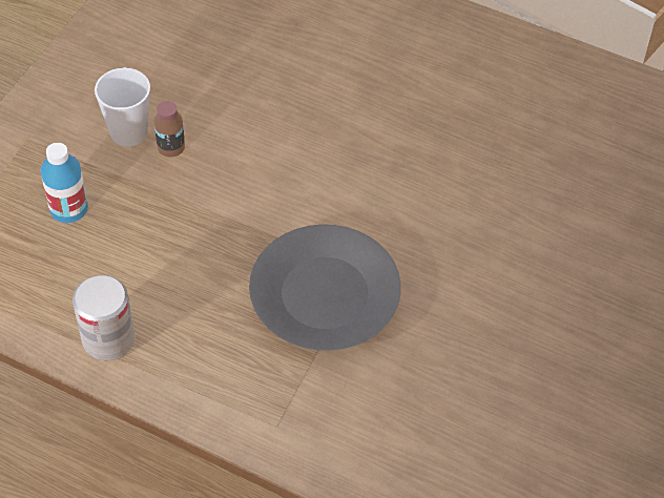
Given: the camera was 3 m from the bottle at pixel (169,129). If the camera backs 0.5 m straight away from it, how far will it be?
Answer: 3.5 m.
